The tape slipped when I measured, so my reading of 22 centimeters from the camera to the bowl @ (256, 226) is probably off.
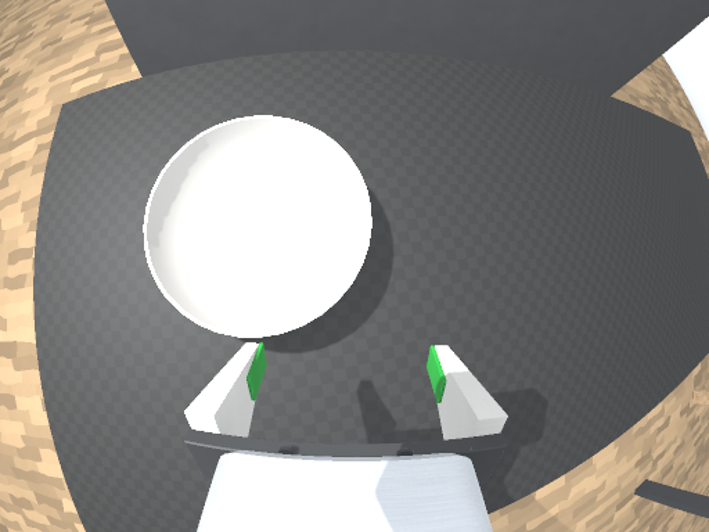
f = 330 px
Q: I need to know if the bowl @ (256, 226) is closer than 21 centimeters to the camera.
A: No.
